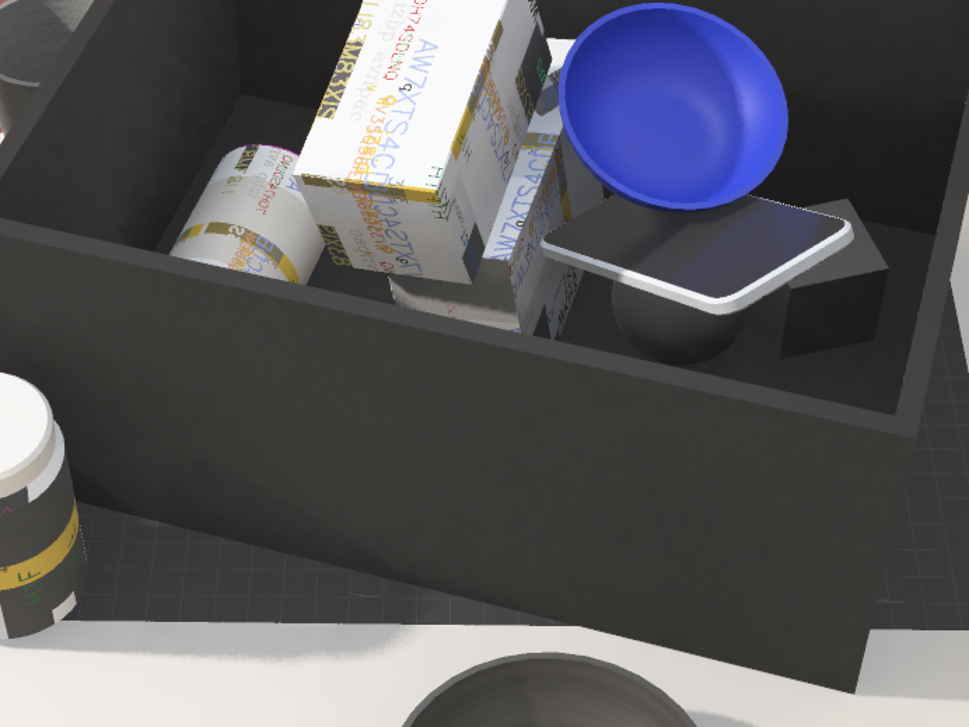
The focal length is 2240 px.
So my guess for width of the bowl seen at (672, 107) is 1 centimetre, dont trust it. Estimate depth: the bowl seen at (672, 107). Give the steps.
Real span ≈ 10.4 cm
Edge pixels: (559, 107), (786, 107)
Span in pixels = 786 - 559 = 227 px
Depth = focal length * real span / span in pixels = 2240 * 10.4 / 227 = 102.6 cm
